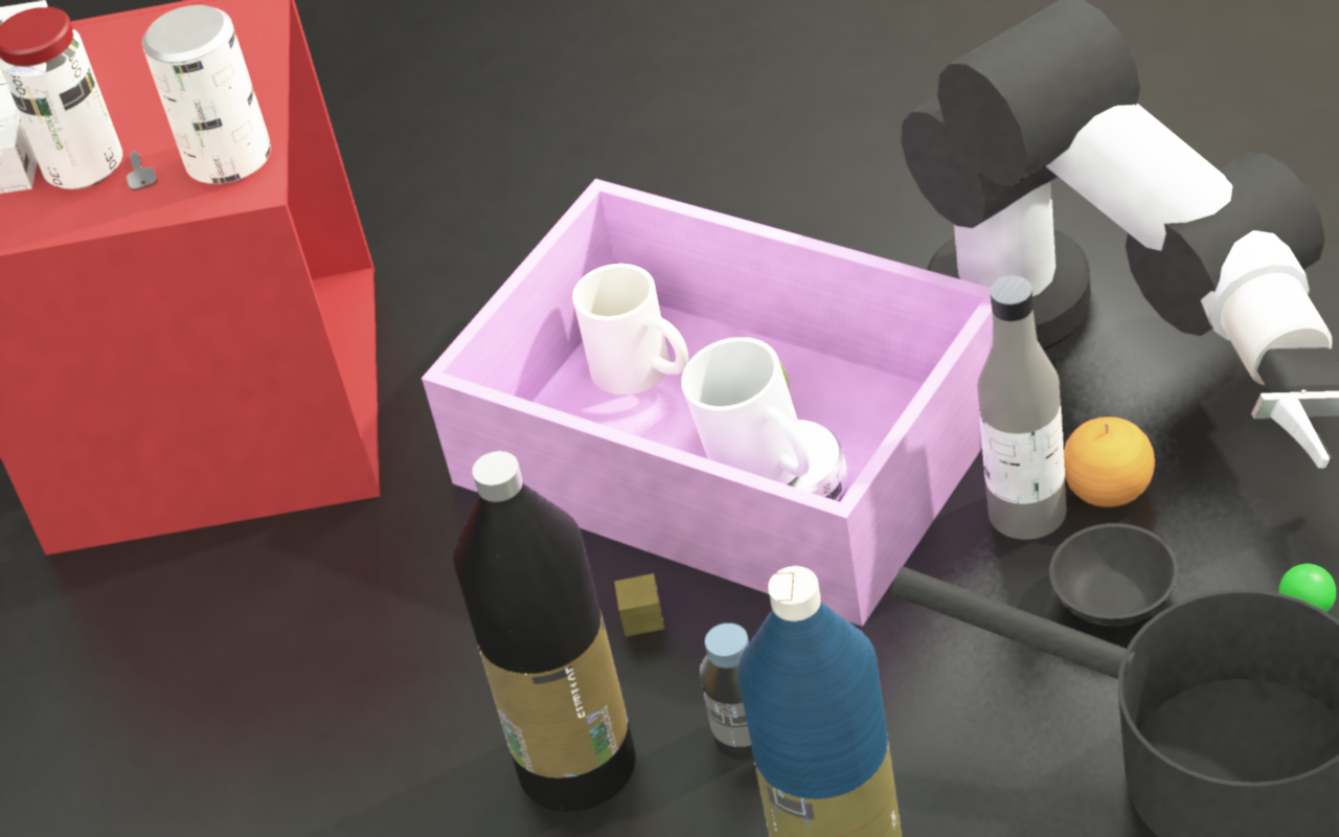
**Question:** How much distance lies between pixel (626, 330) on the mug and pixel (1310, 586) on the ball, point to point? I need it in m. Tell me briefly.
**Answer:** Between pixel (626, 330) on the mug and pixel (1310, 586) on the ball, the distance is 0.6 meters.

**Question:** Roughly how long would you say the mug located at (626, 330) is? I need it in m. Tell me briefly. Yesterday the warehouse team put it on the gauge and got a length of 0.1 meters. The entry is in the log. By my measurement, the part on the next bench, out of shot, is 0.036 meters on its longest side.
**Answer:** The true length of the mug located at (626, 330), not its pixel size, is 0.1 meters.

